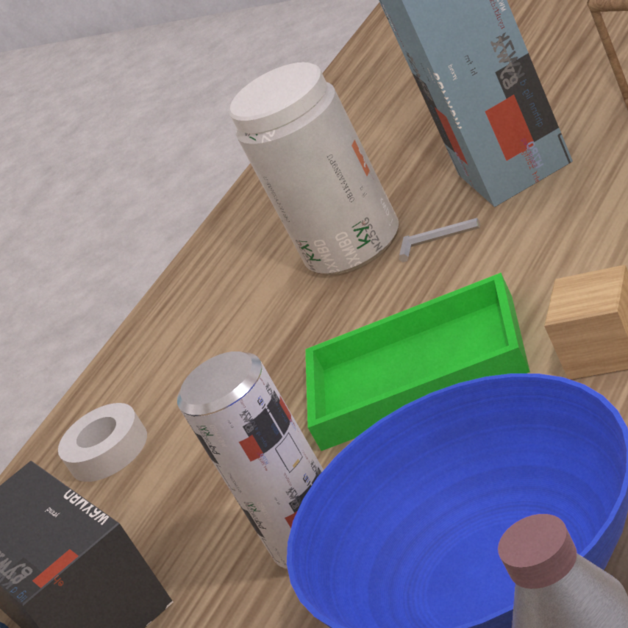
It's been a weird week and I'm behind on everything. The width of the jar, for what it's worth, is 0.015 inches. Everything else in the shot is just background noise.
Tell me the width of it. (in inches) 0.015 inches can't be right. It looks like about 3.1 inches.
